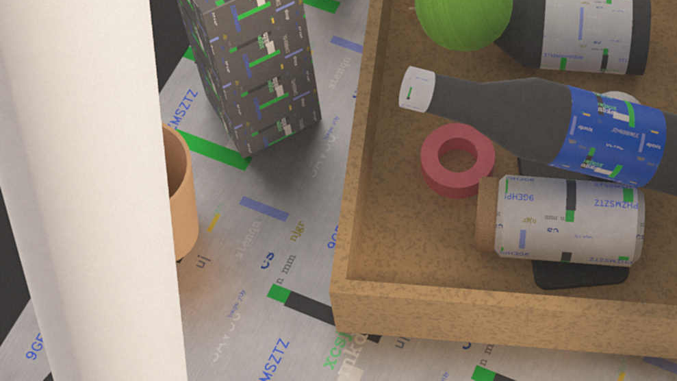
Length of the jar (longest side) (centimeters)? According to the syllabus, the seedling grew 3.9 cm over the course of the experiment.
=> About 12.3 centimetres
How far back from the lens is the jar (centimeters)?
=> About 92.5 centimetres
